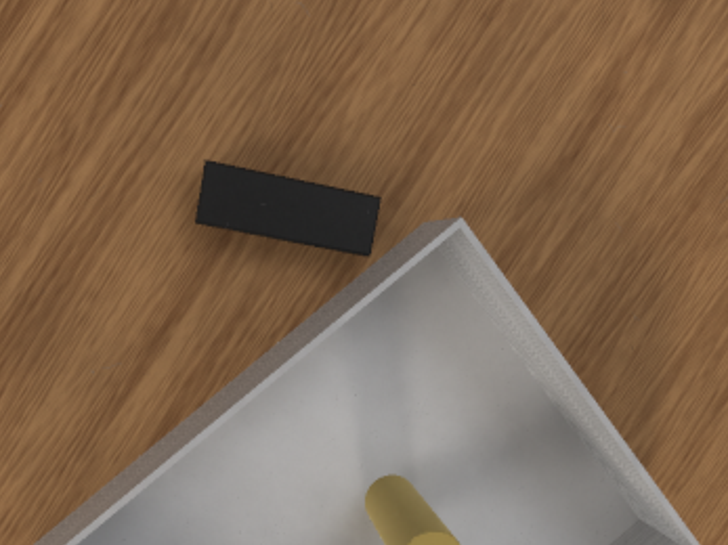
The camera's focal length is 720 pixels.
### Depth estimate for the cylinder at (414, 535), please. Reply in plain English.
Roughly 10.6 inches from the viewpoint.

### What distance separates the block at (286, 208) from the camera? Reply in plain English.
The depth is 12.3 inches.

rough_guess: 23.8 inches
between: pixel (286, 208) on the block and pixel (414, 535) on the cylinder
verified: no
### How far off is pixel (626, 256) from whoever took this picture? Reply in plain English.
That's 14.2 inches.

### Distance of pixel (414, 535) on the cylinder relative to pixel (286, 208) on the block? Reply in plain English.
It comes to 5.7 inches.

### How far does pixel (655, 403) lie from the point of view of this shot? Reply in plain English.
14.4 inches or so.

